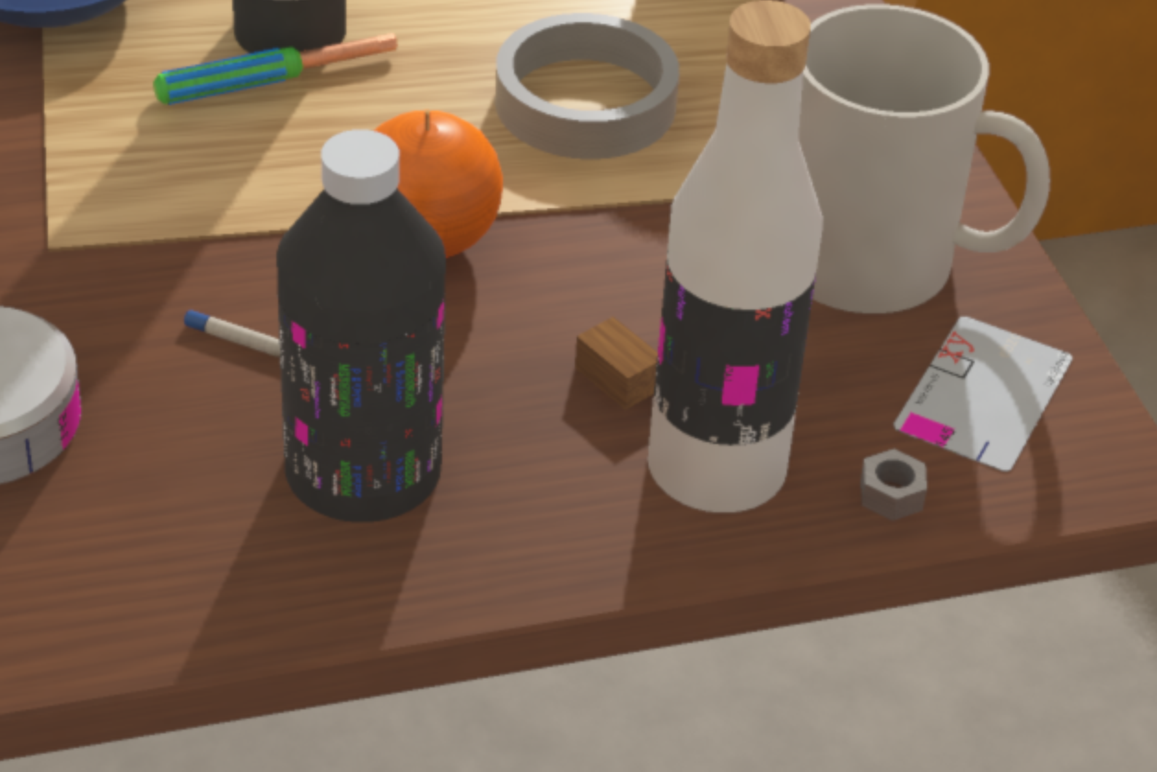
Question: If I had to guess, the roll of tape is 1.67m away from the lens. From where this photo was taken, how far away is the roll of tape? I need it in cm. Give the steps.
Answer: Real size ≈ 9.0 cm
Edges: (496, 86), (677, 86)
Size in pixels = 677 − 496 = 181 px
Focal length ≈ 2440 px
Depth = focal length × real size / size in pixels = 2440 × 9.0 / 181 = 121.3 cm
